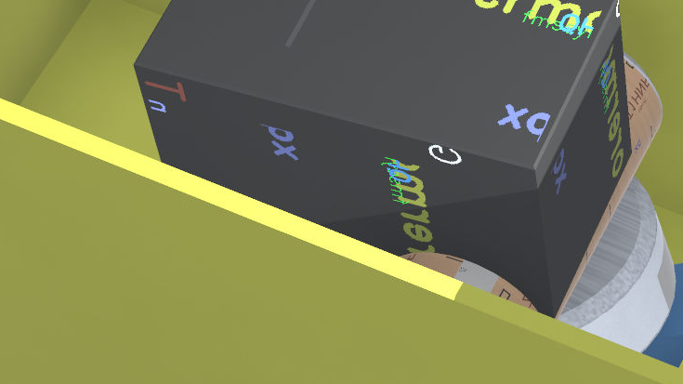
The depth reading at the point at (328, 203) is 90.2 cm.
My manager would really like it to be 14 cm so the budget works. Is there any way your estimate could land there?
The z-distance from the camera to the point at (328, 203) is 90.2 cm.
